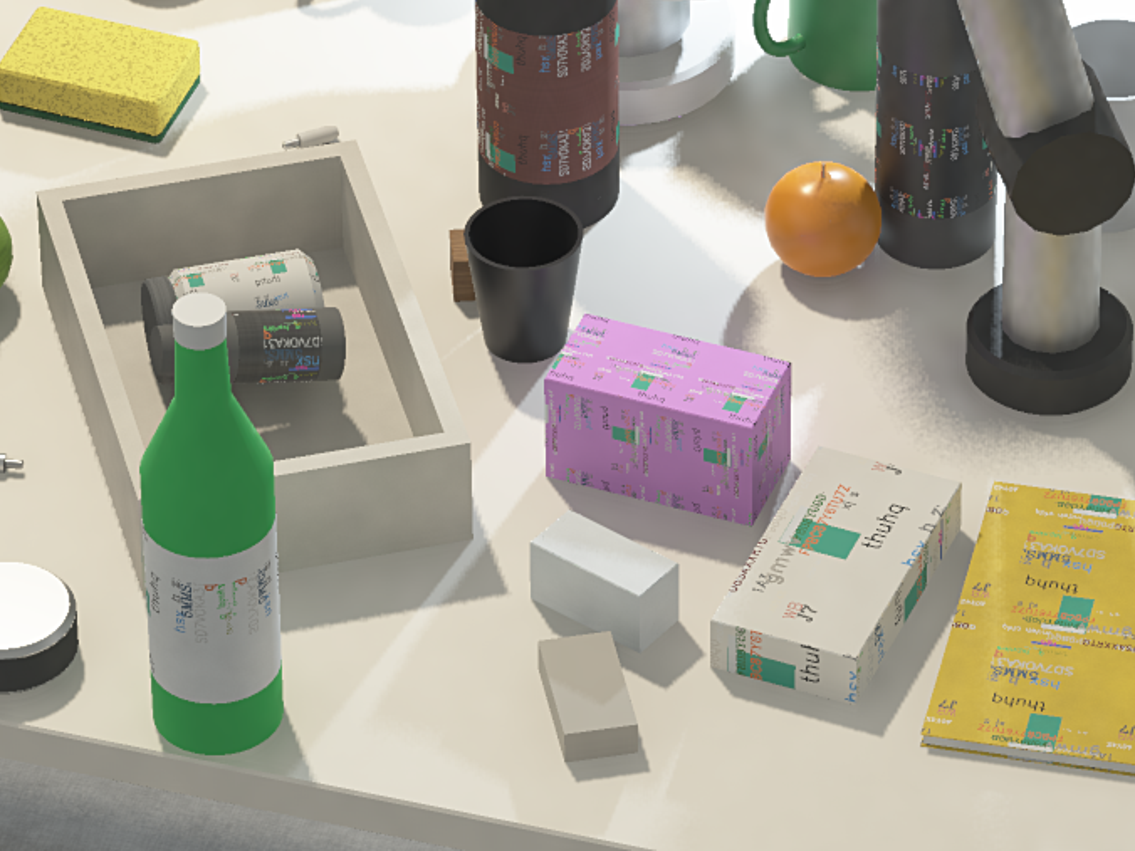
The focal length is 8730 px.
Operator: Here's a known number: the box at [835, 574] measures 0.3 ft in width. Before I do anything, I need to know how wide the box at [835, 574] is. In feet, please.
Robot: The stated value is 0.3 ft.
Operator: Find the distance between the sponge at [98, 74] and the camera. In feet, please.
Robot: The camera is 16.3 ft from the sponge at [98, 74].
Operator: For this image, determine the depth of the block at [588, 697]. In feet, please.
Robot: 15 ft from the camera.
